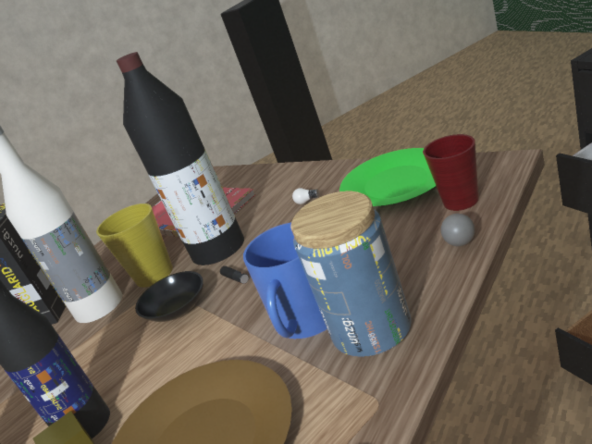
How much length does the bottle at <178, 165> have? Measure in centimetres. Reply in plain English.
Roughly 31.5 cm.
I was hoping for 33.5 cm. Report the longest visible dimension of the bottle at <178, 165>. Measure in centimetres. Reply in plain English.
I make the bottle at <178, 165> about 31.5 cm.
